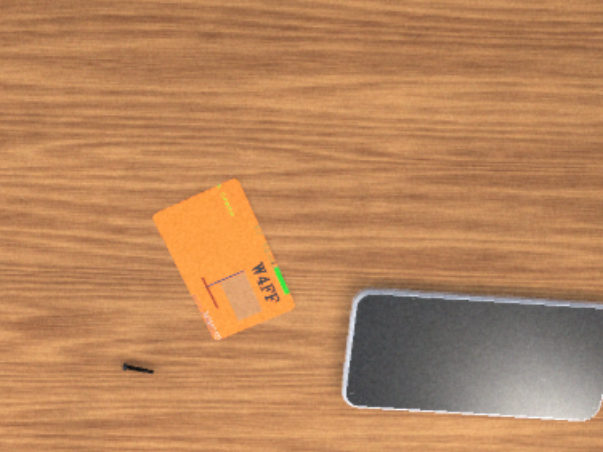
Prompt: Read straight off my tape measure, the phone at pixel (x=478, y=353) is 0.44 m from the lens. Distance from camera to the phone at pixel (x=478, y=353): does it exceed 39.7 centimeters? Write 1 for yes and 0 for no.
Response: 1

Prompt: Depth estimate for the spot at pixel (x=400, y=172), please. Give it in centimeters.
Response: Depth: 41.5 centimeters.

